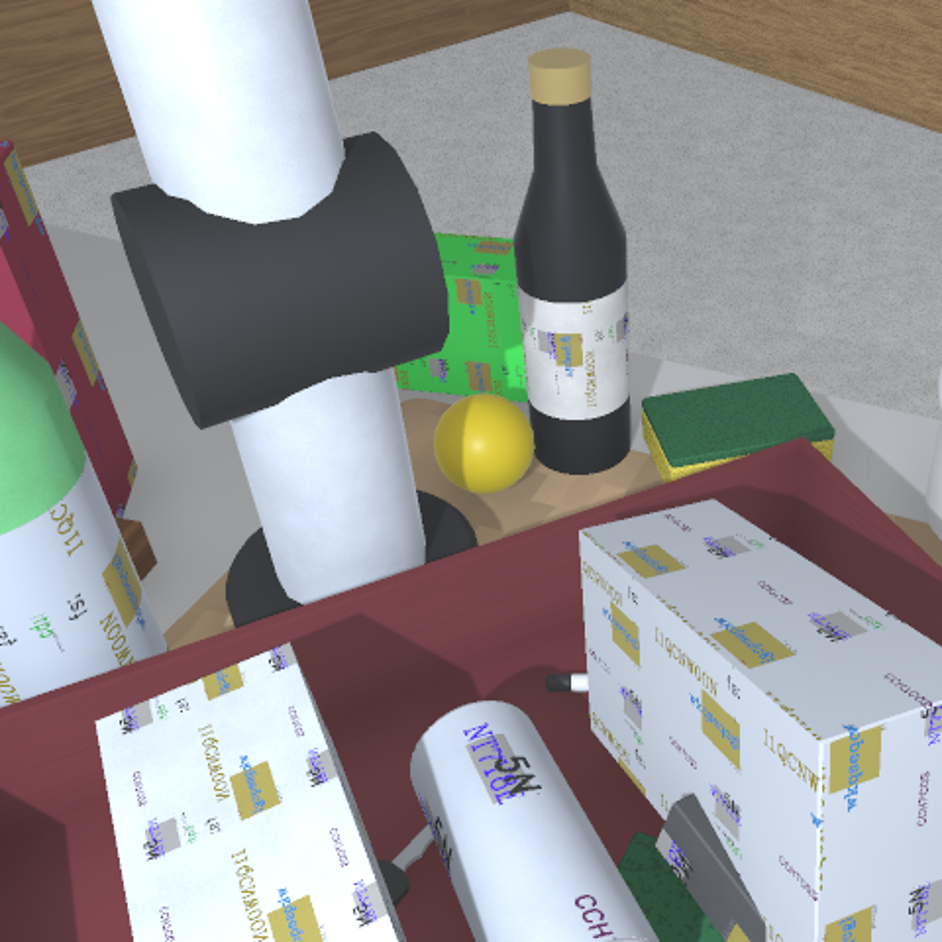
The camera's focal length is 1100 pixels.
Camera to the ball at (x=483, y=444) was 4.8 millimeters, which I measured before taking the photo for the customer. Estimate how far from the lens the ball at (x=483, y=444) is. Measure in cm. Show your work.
4.8 millimeters can't be right, so I'll go by the picture.
Physical size ~ 5.4 cm
Edge pixels: (434, 444), (532, 444)
Apparent size = 532 - 434 = 98 px
Distance from the camera = focal length * physical size / apparent size = 1100 * 5.4 / 98 = 60.6 cm
